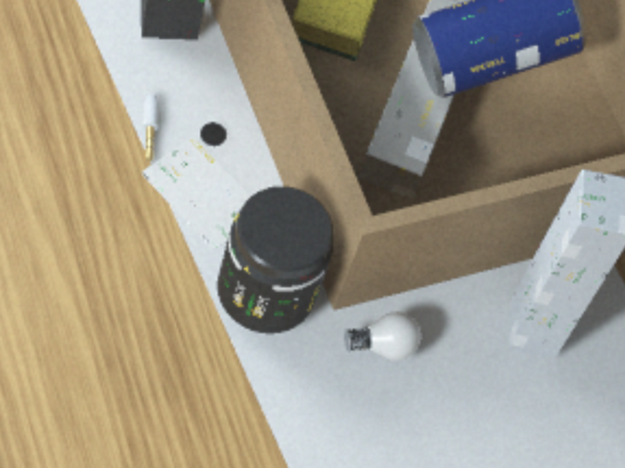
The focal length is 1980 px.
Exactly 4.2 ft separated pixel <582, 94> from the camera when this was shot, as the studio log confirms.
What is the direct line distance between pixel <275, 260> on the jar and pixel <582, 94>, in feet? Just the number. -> 0.9
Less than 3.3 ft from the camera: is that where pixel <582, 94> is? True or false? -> False.
